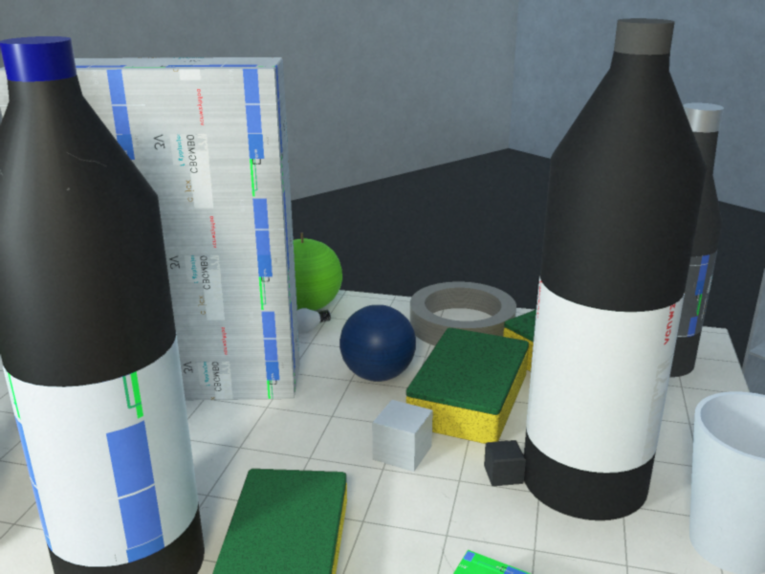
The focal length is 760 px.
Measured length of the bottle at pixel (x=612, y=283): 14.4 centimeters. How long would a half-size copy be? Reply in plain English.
Going by the figure you gave, it's 7.2 centimeters.
